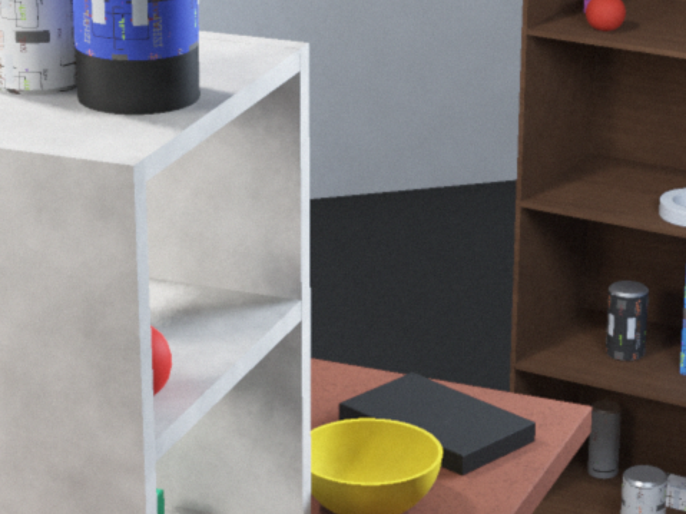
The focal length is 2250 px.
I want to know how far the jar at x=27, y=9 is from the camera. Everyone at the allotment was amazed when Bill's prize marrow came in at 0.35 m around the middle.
approximately 1.6 m
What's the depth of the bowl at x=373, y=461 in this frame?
approximately 2.01 m
